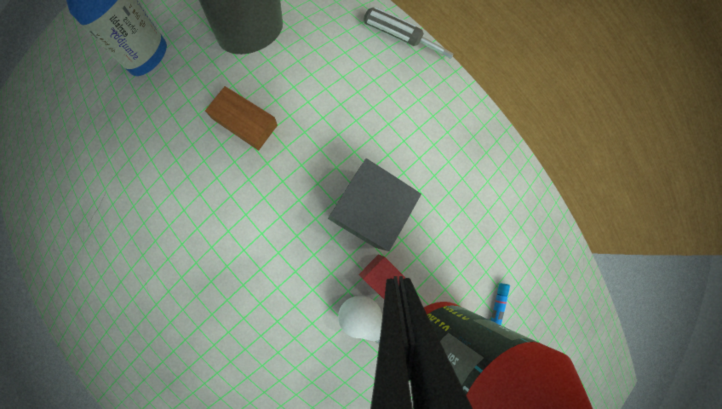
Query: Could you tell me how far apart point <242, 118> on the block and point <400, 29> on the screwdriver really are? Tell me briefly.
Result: roughly 6.3 inches
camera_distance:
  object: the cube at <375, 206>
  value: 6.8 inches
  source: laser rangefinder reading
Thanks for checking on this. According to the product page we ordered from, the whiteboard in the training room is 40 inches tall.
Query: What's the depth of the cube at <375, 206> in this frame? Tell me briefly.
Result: Based on your figure, 6.8 inches.
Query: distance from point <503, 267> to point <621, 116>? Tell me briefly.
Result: It comes to 18.1 inches.
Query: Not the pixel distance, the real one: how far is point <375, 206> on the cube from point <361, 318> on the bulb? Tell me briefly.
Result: 2.9 inches
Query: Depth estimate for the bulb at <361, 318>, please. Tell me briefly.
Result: 6.9 inches from the camera.
